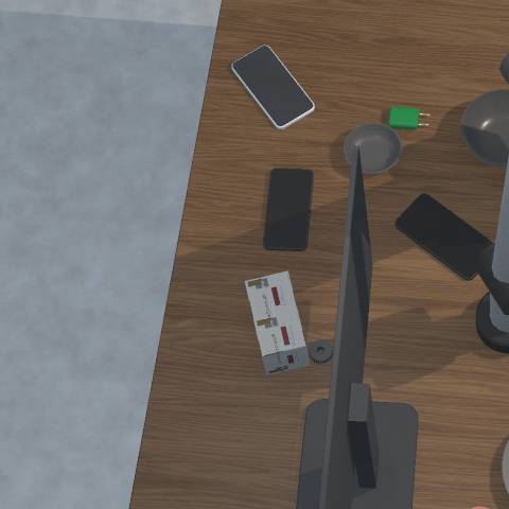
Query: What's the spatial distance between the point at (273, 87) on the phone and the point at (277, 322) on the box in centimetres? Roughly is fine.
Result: 46 centimetres
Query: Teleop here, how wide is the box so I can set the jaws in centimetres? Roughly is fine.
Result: 7 centimetres
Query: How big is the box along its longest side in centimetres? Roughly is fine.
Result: 15 centimetres
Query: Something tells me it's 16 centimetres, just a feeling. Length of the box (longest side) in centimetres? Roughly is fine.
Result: 15 centimetres
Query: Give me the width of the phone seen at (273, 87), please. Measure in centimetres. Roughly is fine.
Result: 7 centimetres
